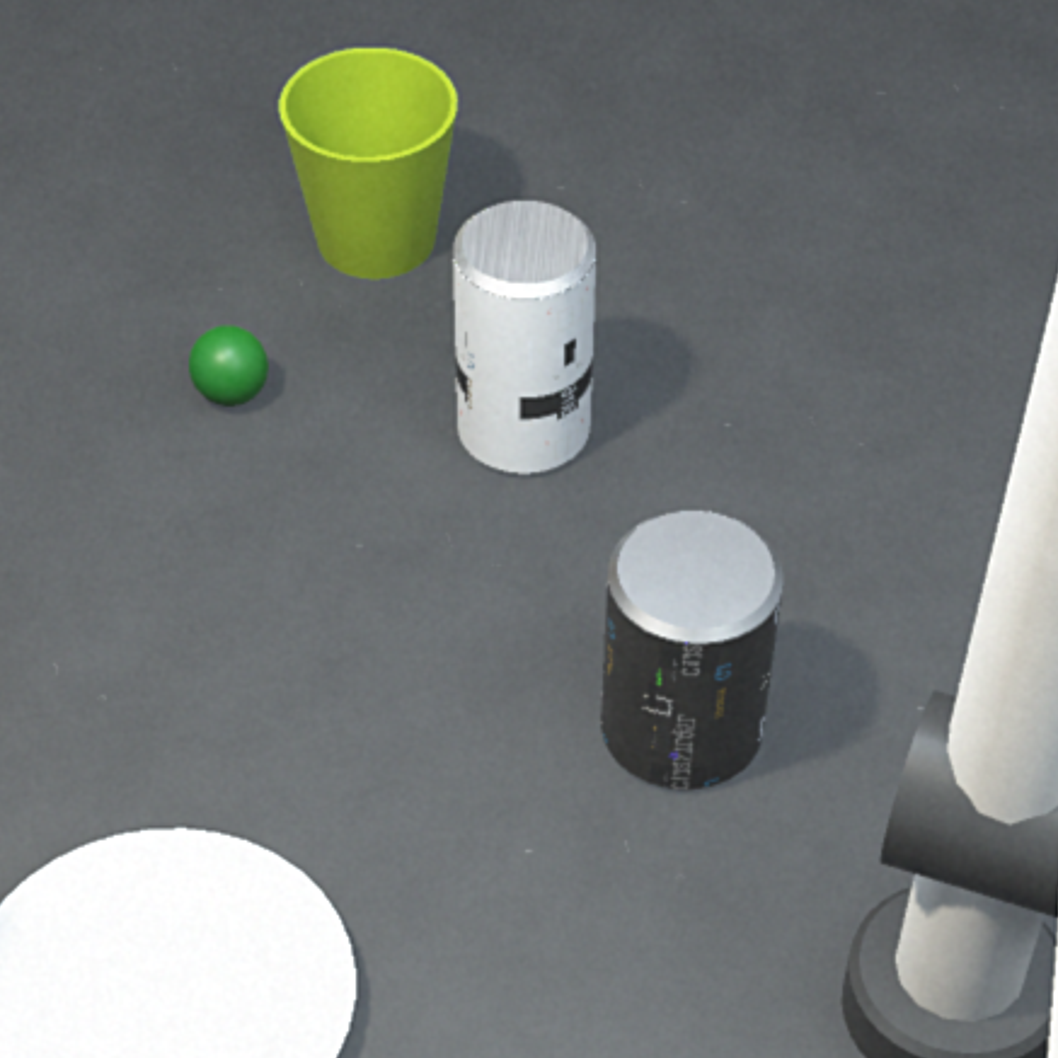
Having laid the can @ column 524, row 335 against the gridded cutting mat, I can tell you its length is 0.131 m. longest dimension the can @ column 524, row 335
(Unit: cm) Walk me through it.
True size = 13.1 cm (from the question)
Answer: 13.1 cm
